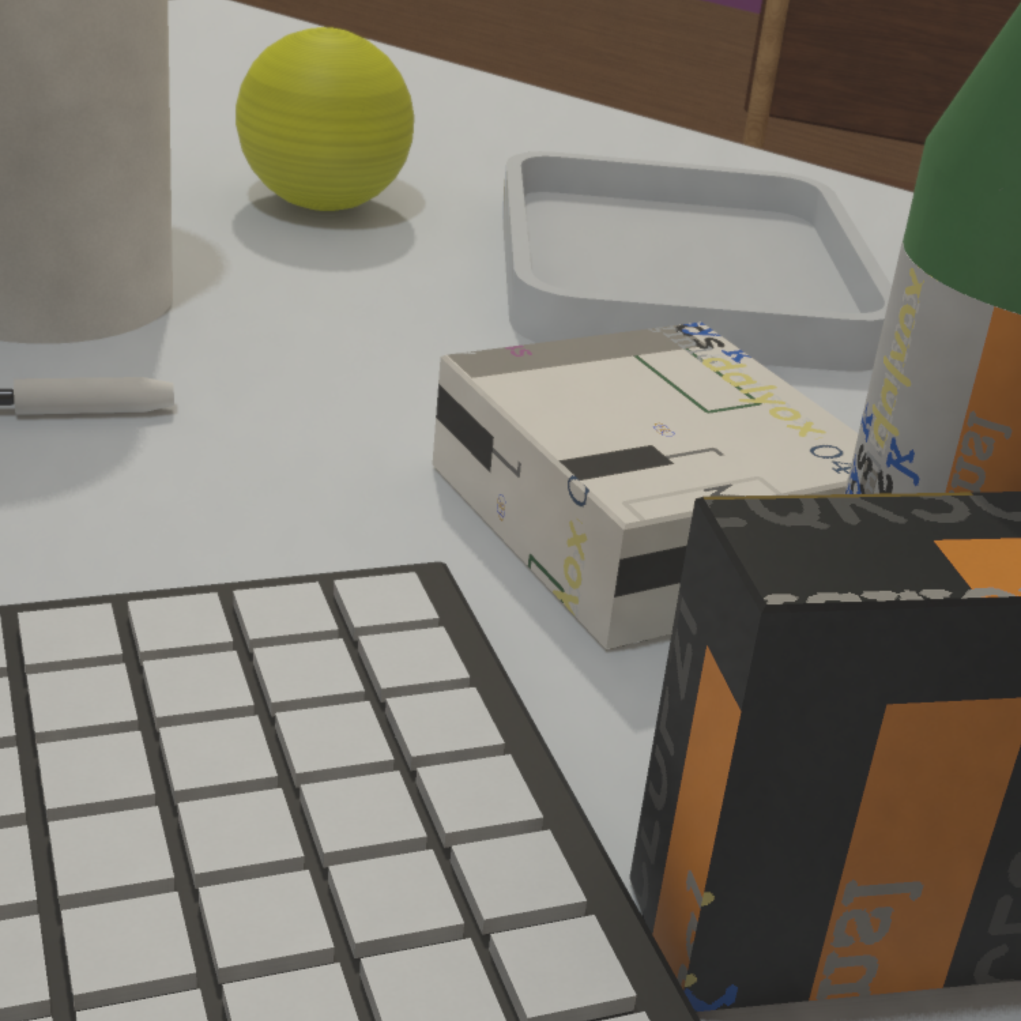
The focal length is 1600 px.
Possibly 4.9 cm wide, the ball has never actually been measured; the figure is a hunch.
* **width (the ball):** 5.5 cm
